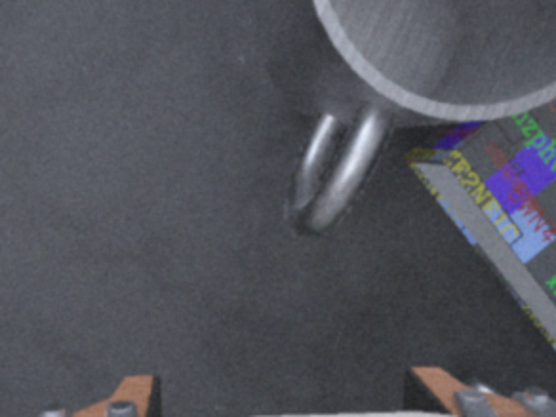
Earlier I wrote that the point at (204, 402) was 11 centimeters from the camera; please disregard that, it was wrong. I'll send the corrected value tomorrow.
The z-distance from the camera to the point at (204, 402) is 20 centimeters.
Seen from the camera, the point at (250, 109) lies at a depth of 19 centimeters.
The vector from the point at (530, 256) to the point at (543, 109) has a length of 5 centimeters.
